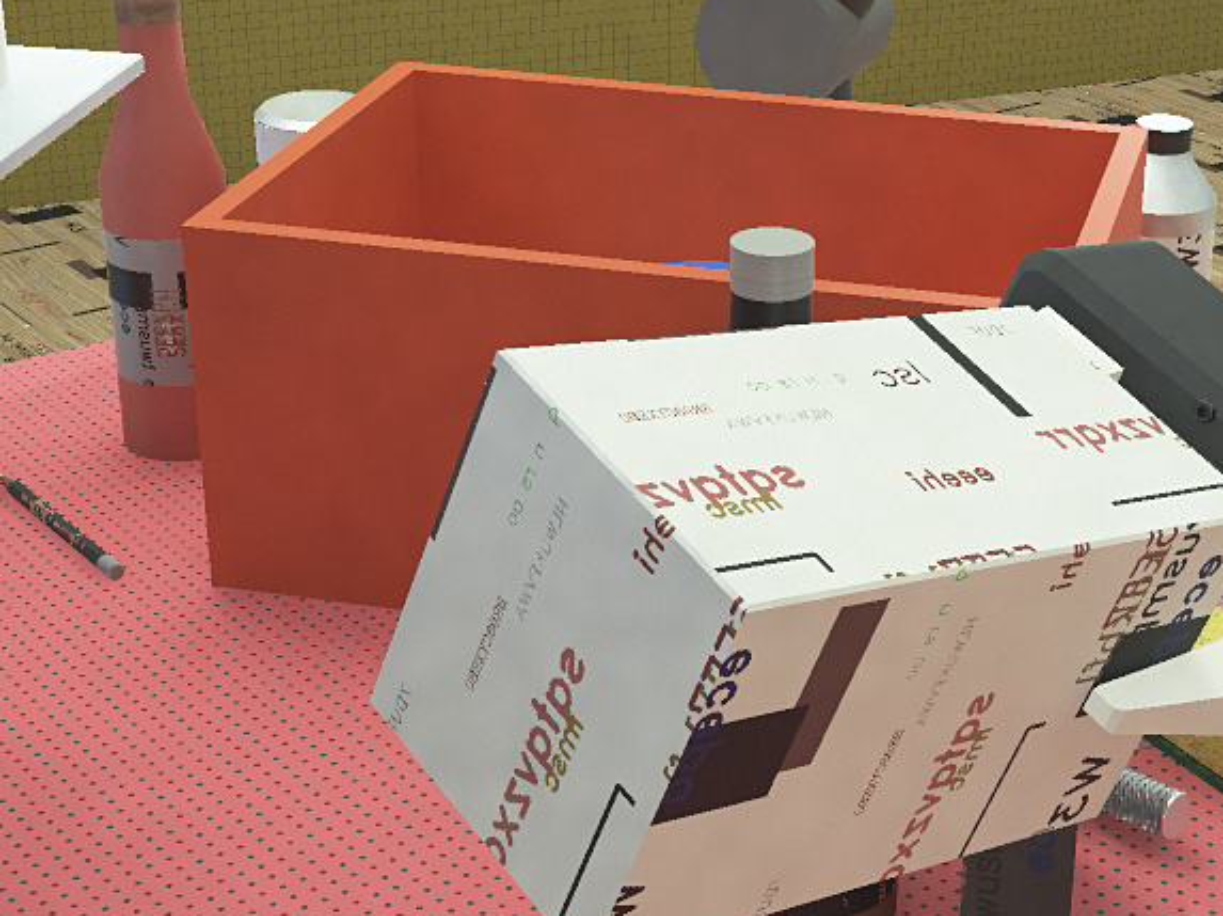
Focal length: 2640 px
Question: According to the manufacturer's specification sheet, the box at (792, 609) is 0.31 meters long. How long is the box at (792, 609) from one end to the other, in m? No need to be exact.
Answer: 0.31 meters

